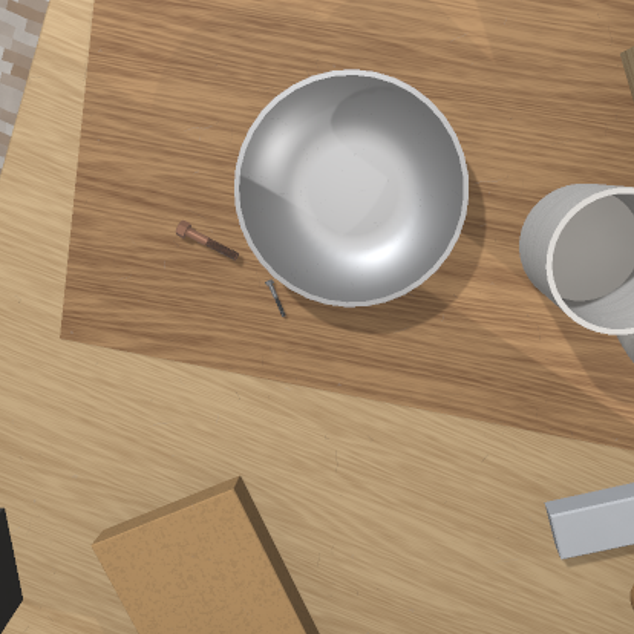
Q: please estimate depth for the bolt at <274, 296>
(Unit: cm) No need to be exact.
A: 42 cm.
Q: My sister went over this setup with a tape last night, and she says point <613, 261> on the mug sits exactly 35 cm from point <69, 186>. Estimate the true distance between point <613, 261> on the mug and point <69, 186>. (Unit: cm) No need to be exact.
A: 35 cm.
